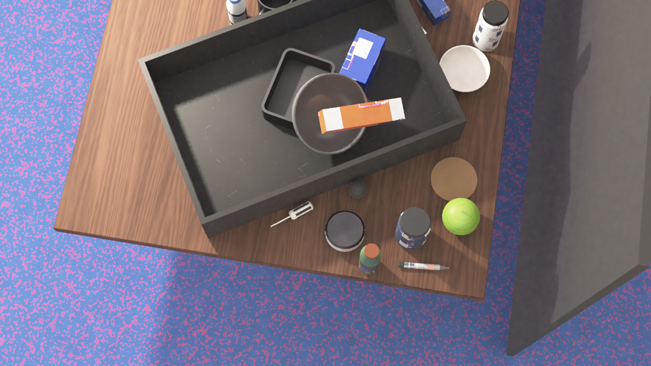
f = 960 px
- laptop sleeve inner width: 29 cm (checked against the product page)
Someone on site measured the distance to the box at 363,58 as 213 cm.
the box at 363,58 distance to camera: 213 cm.
